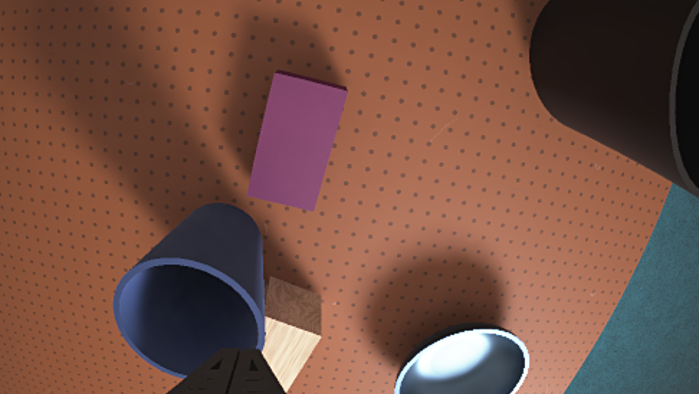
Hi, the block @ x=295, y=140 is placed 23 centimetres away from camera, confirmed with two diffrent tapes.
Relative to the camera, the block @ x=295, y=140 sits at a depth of 23 centimetres.
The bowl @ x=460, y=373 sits 33.1 centimetres from the camera.
